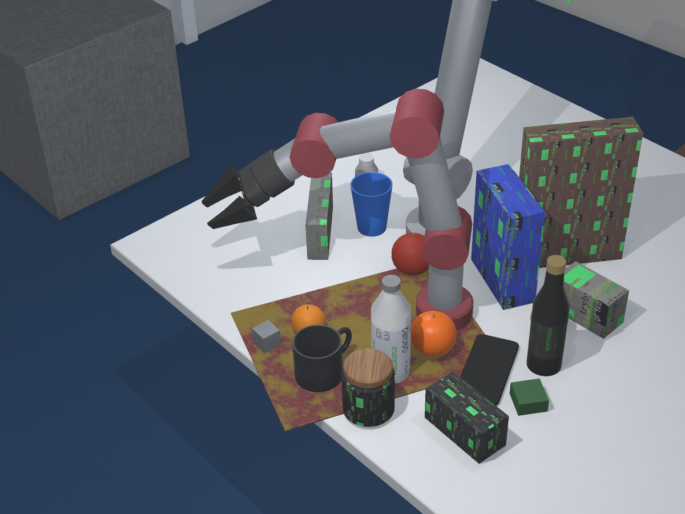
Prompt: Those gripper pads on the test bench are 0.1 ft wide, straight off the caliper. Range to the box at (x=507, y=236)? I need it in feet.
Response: 6.5 ft

